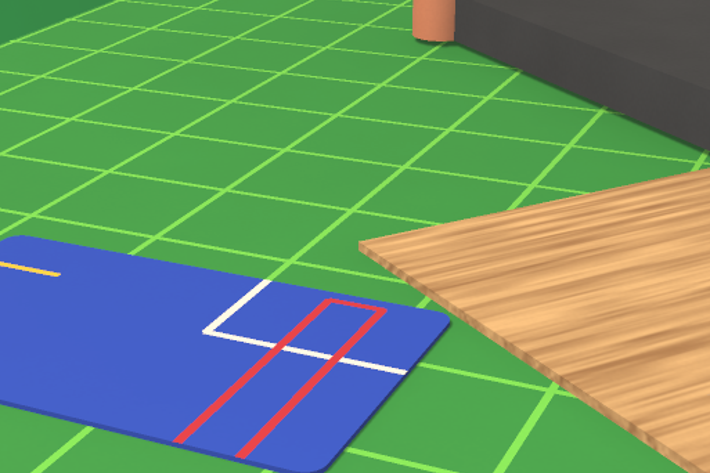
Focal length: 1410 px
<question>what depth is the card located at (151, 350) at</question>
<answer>214 mm</answer>
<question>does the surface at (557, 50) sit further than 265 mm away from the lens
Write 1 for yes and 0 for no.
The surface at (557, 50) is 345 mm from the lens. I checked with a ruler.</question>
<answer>1</answer>
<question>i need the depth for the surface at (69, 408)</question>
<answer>197 mm</answer>
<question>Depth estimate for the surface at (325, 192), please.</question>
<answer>281 mm</answer>
